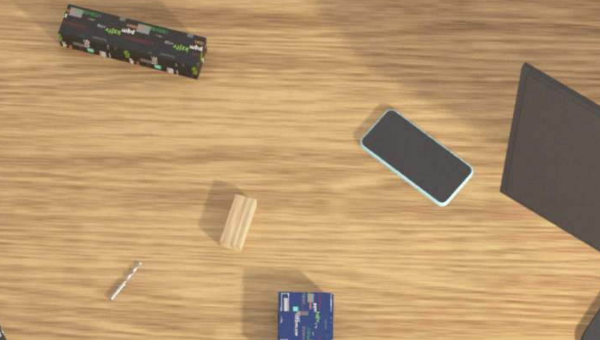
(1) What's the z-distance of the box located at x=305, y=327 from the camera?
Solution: Approx. 3.23 m
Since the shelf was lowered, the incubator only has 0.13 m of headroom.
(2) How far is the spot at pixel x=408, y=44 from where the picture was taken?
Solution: Approx. 3.43 m
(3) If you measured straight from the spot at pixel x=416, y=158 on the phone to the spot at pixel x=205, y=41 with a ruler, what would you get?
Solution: Approx. 0.32 m
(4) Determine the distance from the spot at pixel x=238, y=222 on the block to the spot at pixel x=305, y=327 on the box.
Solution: Approx. 0.17 m
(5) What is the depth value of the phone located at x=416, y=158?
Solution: Approx. 3.35 m
